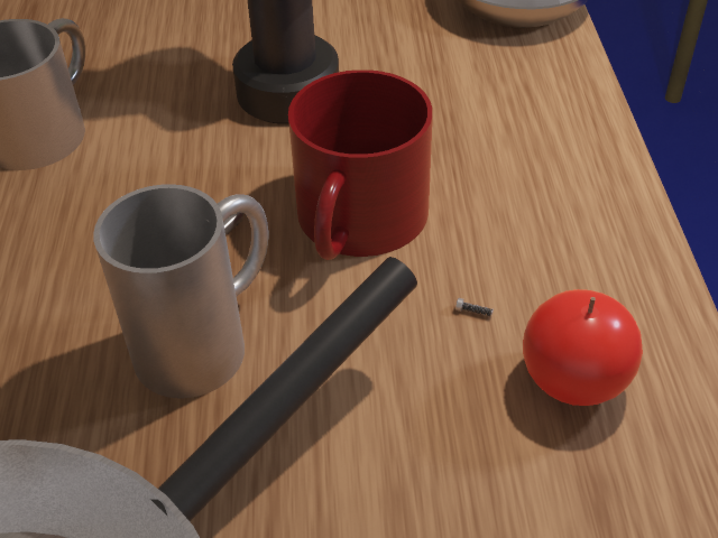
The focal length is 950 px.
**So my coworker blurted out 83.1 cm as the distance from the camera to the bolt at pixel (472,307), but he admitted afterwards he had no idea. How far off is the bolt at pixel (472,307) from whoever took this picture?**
56.7 cm

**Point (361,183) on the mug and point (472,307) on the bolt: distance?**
9.9 cm

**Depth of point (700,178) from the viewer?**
155.4 cm

